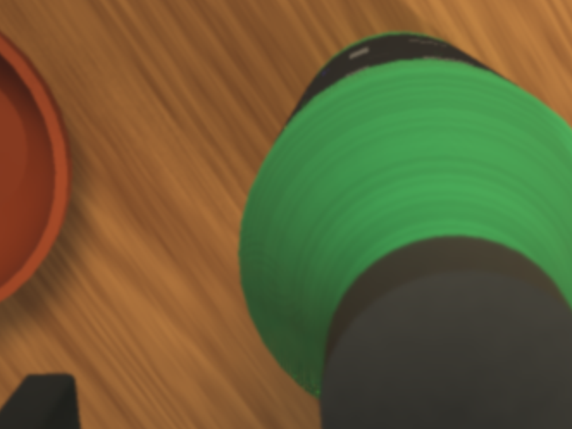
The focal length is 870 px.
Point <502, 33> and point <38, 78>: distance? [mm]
125
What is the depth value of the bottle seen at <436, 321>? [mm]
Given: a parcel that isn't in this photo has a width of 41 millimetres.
87
